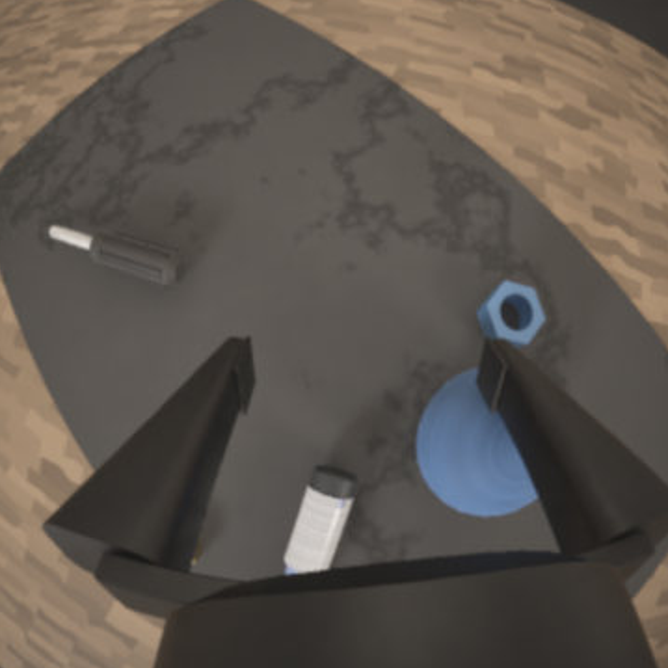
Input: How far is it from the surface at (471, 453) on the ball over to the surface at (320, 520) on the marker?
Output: 6.5cm
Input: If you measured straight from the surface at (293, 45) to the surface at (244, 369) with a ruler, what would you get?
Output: 22cm
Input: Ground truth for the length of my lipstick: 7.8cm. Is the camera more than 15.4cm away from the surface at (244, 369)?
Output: no
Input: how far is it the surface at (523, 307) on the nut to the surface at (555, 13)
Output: 29.1cm
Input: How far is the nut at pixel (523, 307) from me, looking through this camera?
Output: 16.1cm
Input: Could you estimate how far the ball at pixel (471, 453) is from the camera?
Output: 10.8cm
